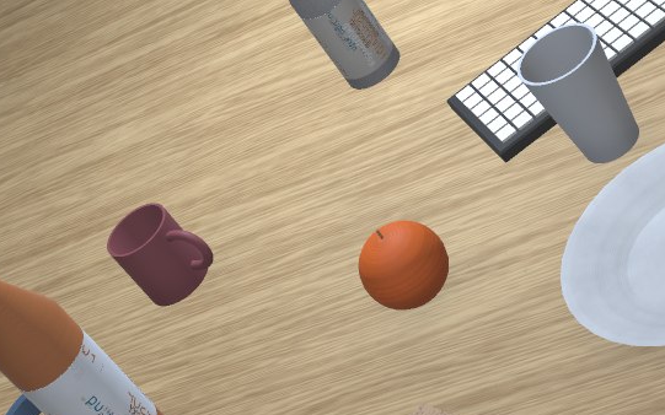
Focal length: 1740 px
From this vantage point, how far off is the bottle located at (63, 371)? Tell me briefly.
Looks like 4.8 ft.
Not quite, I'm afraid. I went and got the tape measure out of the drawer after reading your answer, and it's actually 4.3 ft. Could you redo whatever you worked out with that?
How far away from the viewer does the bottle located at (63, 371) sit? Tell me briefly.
It's 4.3 ft, as stated.
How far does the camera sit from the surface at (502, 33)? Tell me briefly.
The camera is 5.1 ft from the surface at (502, 33).
